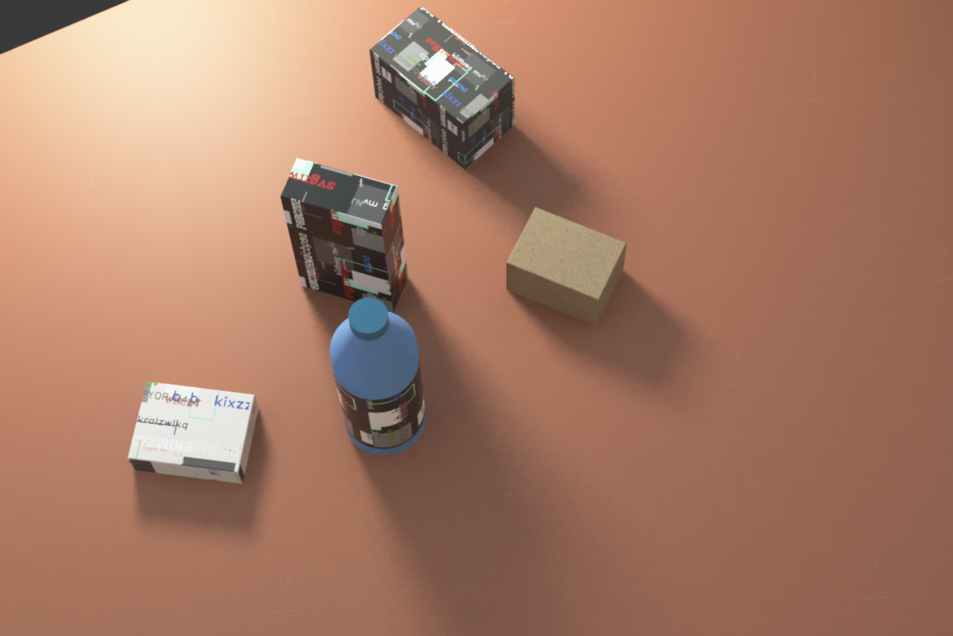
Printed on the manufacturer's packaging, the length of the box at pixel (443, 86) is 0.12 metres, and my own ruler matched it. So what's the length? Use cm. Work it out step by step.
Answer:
Actual span ≈ 12.0 cm (from the question)
Answer: 12.0 cm
